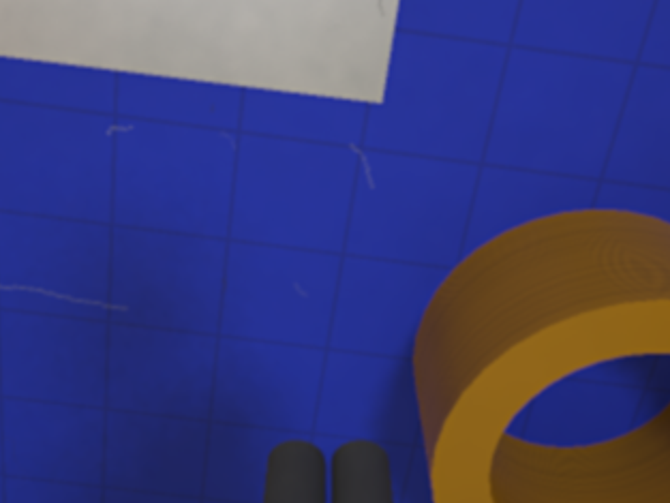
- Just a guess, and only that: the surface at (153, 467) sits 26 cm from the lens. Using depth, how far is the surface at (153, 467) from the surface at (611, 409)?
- The surface at (153, 467) and the surface at (611, 409) are 15.9 cm apart.
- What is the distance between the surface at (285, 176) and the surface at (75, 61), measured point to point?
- Measured point to point, the surface at (285, 176) and the surface at (75, 61) are 6.7 cm apart.
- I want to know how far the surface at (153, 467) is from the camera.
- In camera coordinates, the surface at (153, 467) has a depth of 26.8 cm.
